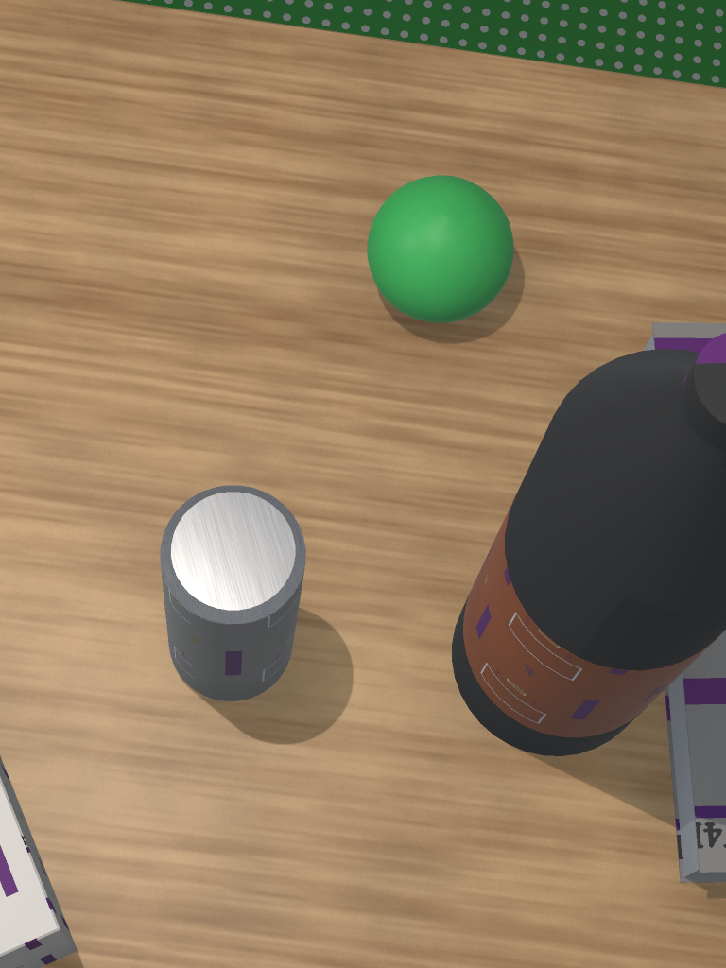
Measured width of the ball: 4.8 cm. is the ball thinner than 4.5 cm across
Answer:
No
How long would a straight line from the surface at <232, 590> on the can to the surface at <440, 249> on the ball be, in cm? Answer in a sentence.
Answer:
A straight line from the surface at <232, 590> on the can to the surface at <440, 249> on the ball would be 15.6 cm long.
